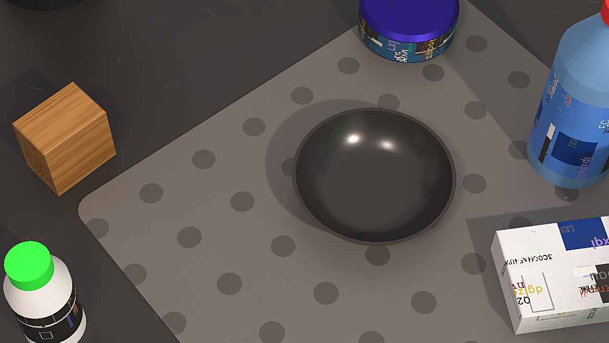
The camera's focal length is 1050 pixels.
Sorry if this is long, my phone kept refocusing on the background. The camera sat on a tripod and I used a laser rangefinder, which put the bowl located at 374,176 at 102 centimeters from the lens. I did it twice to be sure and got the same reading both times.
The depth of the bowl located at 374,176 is 102 centimeters.
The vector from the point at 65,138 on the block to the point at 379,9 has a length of 35.1 centimeters.
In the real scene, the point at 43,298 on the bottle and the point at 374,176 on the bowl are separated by 34.1 centimeters, point to point.
